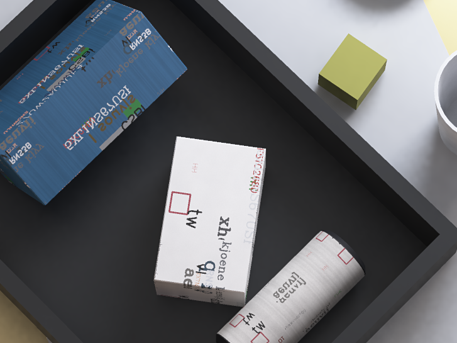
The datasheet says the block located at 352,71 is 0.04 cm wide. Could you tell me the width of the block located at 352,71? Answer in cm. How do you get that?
0.04 cm can't be right, so I'll go by the picture.
Depth ≈ 187.1 cm
Opposite edges: (331, 56), (373, 86)
Span in the image = √((373 − 331)² + (86 − 56)²) = 52 px
Focal length ≈ 2160 px
Physical span = depth × span in the image / focal length = 187.1 × 52 / 2160 = 4.5 cm
